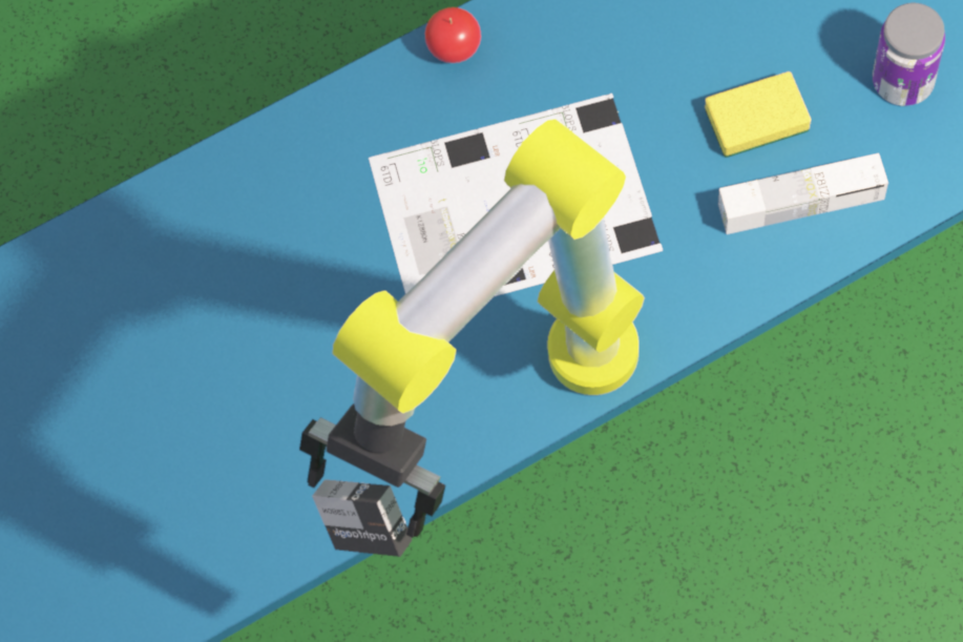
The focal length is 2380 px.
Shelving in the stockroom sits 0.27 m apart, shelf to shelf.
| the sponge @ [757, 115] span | 0.11 m. |
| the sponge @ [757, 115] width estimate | 0.08 m. |
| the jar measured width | 0.07 m. |
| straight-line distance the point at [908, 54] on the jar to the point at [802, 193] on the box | 0.2 m. |
